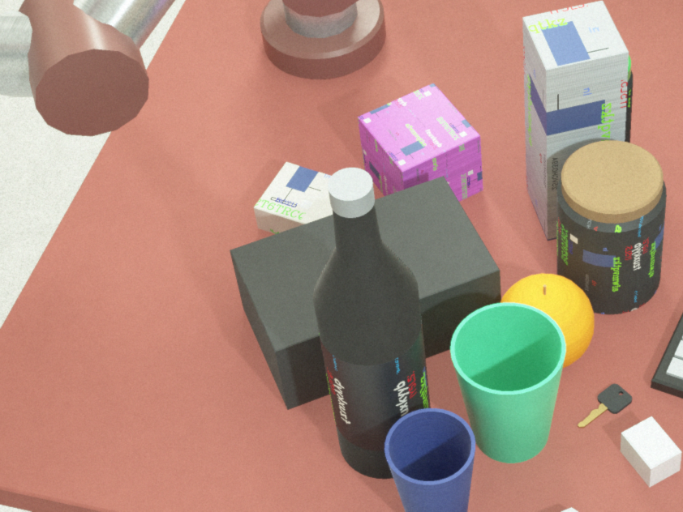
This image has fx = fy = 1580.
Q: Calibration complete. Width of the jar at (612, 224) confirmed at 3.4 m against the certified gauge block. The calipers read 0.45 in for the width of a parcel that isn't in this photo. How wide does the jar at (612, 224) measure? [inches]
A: About 3.4 in, going by the photo. Is 3.4 m a typo?
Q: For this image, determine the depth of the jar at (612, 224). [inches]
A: 49.4 in
